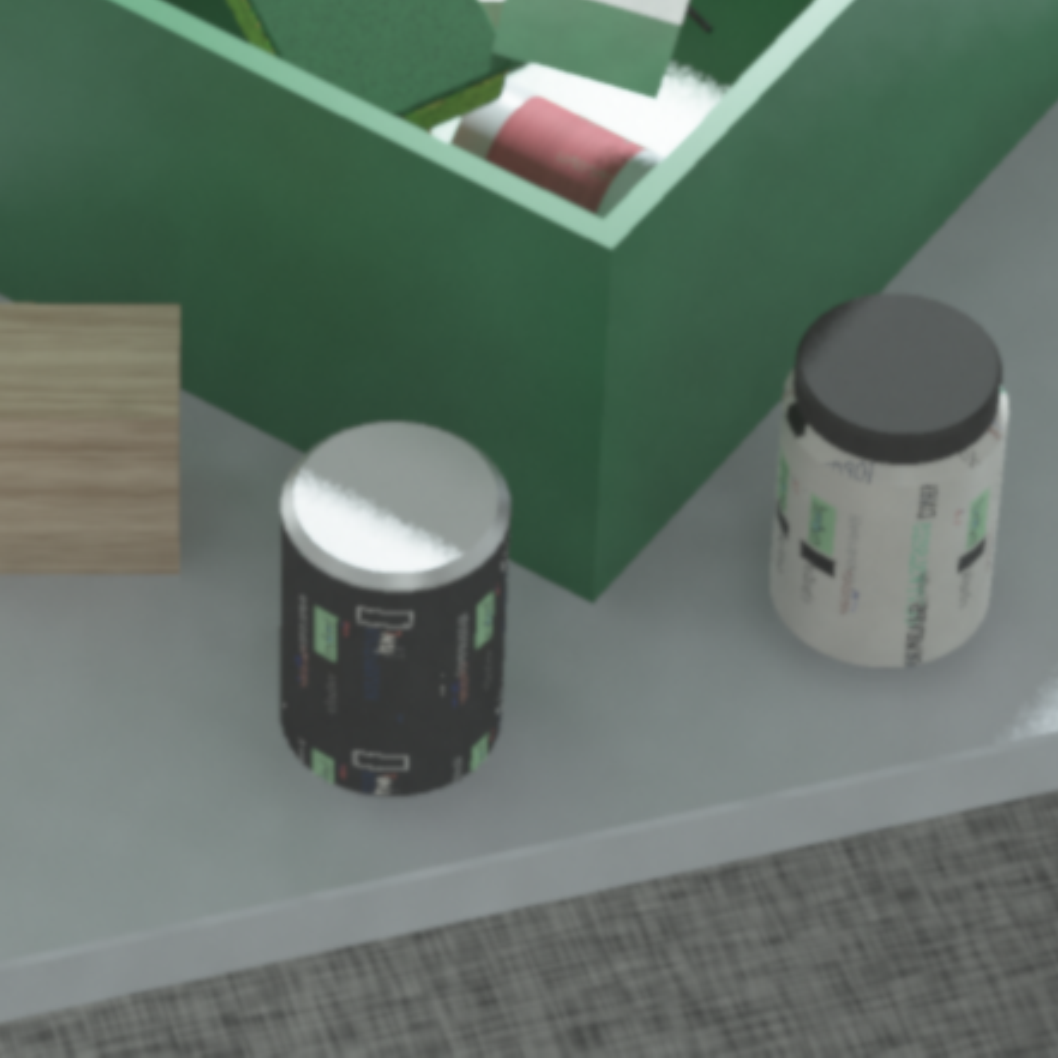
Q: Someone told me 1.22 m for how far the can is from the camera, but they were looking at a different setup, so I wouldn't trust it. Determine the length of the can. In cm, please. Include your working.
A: Depth ≈ 256.6 cm
Endpoints: (392, 797), (397, 423)
Size in the image = √((397 − 392)² + (797 − 423)²) = 374 px
Focal length ≈ 7850 px
True size = depth × size in the image ÷ focal length = 256.6 × 374 ÷ 7850 = 12.2 cm
